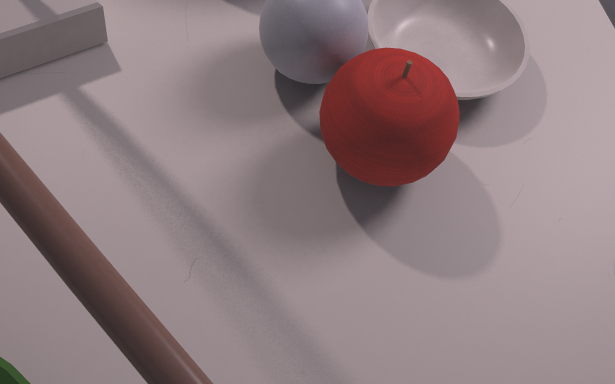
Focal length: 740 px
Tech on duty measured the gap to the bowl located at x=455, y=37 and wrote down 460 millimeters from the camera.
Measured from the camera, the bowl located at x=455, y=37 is 460 millimeters away.
